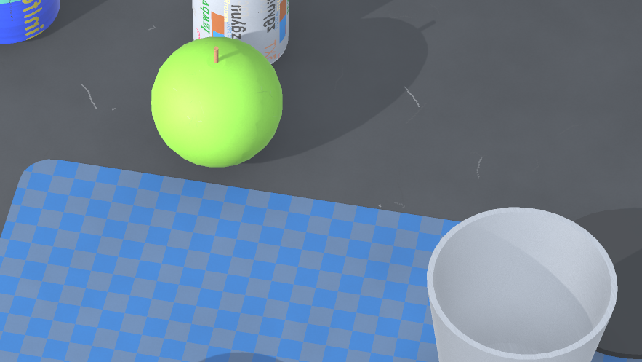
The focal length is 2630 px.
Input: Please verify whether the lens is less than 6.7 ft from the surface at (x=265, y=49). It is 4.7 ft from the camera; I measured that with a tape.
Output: yes
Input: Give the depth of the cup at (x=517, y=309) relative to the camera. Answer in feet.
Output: 4.3 ft
